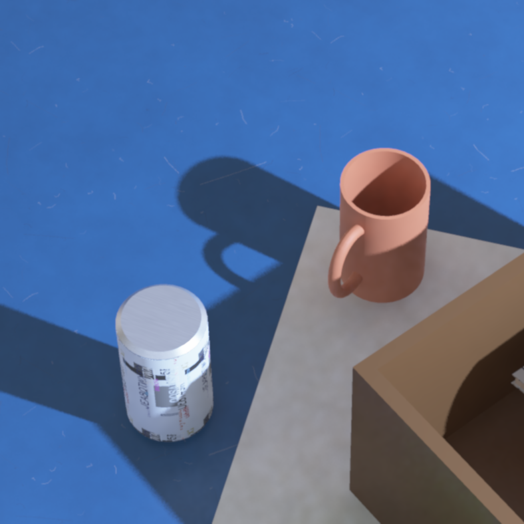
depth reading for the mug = 1.67 meters
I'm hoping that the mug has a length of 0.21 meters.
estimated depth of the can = 1.56 meters
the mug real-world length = 0.13 meters
